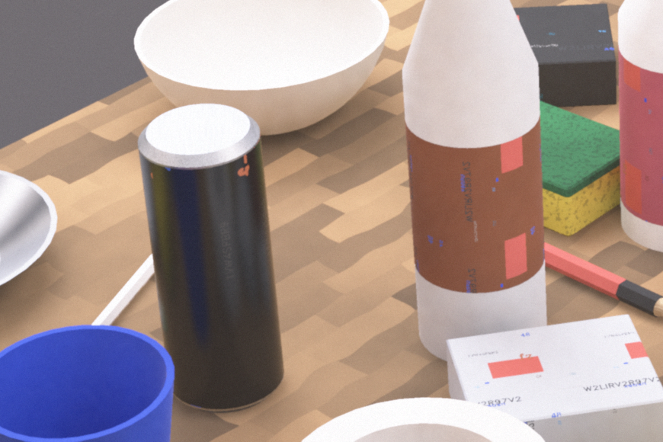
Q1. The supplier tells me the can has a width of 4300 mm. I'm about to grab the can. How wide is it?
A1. I think there's been a mix-up: it looks like 52 mm, not 4300 mm.

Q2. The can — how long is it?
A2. Roughly 140 mm.

